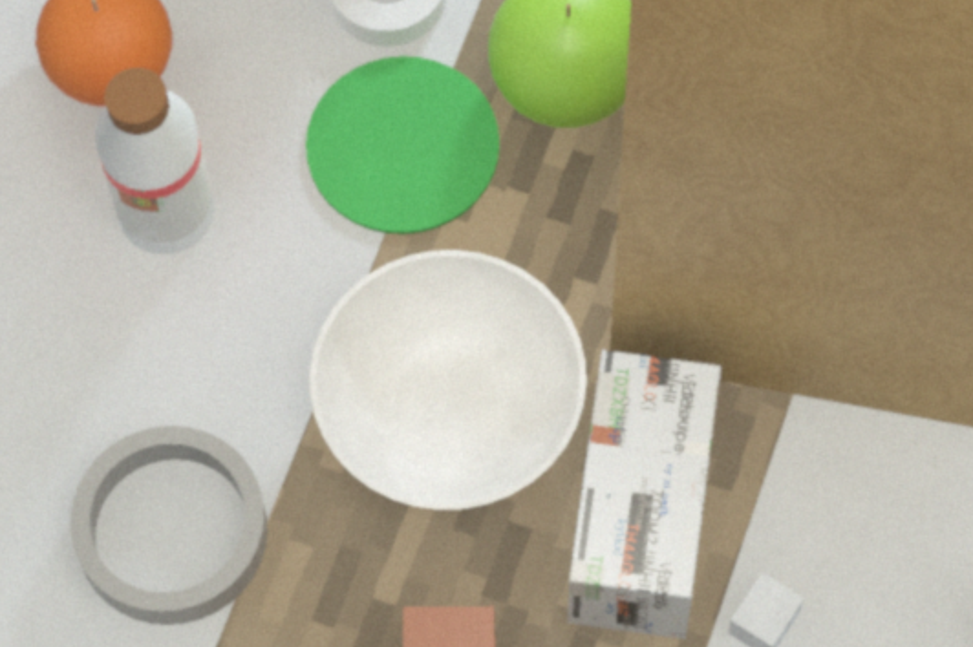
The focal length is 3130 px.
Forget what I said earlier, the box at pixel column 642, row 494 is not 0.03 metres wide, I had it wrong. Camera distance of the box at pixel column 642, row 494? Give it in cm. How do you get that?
Real span ~ 5.7 cm
Opposite edges: (583, 486), (703, 502)
Span in pixels = sqrt((703 - 583)**2 + (502 - 486)**2) = 121 px
Distance = focal length * real span / span in pixels = 3130 * 5.7 / 121 = 147.4 cm
